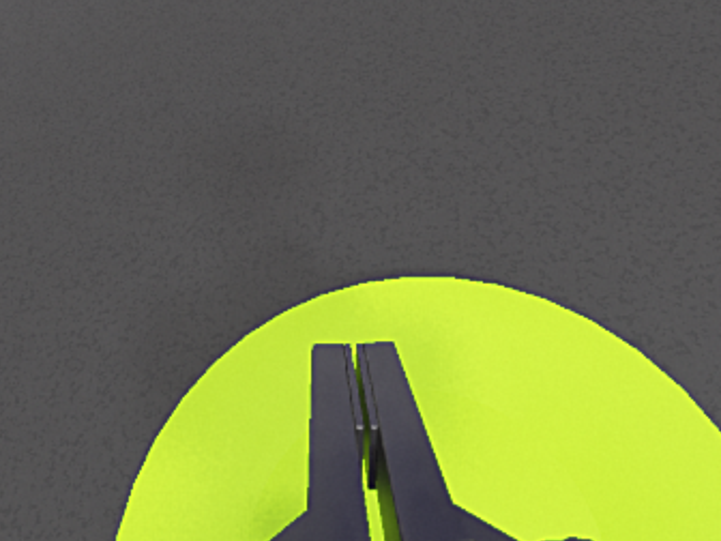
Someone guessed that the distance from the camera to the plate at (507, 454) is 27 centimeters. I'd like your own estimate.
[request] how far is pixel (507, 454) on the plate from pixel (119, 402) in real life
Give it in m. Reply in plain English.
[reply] I'd say 0.181 m.
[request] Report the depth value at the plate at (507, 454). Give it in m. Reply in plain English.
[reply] Approximately 0.222 m.
